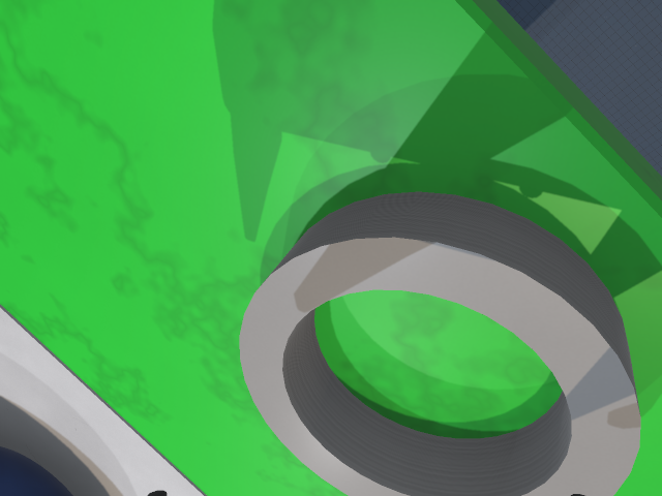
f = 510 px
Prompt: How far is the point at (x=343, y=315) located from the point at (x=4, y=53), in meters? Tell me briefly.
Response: Just about 0.131 m.

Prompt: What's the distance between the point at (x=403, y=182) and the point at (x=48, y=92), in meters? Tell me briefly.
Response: approx 0.113 m

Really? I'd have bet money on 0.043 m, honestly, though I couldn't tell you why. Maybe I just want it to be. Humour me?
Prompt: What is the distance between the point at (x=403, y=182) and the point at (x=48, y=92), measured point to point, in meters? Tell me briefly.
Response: I'd say 0.113 m.

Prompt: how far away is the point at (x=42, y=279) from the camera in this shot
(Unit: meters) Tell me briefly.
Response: Somewhere near 0.208 m.

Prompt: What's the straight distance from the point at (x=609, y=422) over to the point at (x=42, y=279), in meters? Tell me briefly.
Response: roughly 0.206 m

